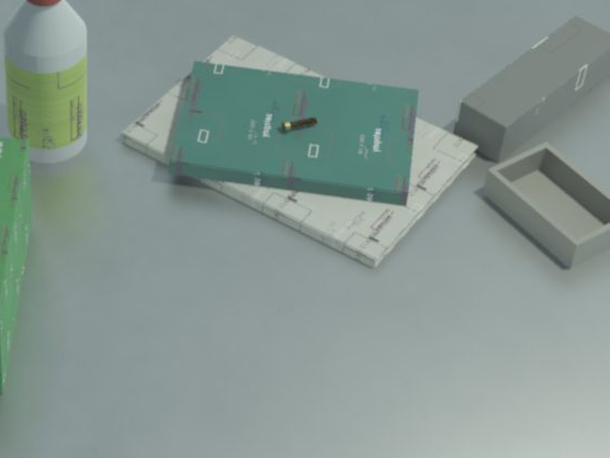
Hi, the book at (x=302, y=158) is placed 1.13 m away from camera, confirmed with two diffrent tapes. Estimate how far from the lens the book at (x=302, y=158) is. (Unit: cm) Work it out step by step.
Distance ≈ 113.0 cm (from the question)
Answer: 113.0 cm
